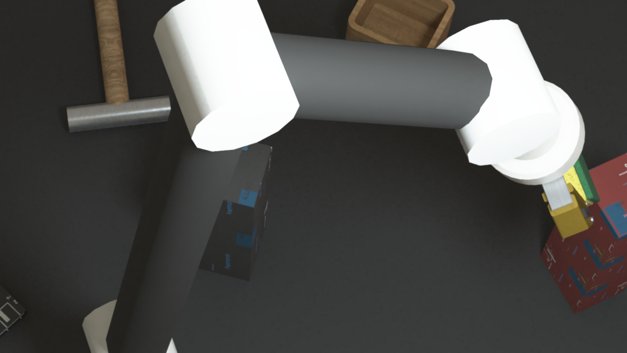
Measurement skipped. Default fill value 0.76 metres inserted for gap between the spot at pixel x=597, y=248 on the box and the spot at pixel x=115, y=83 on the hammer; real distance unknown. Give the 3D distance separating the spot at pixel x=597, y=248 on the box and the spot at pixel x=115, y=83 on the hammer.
about 0.55 metres

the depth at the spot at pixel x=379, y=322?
about 1.74 metres

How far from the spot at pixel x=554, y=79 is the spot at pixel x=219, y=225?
about 0.46 metres

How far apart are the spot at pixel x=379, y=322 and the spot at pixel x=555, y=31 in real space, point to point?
about 0.41 metres

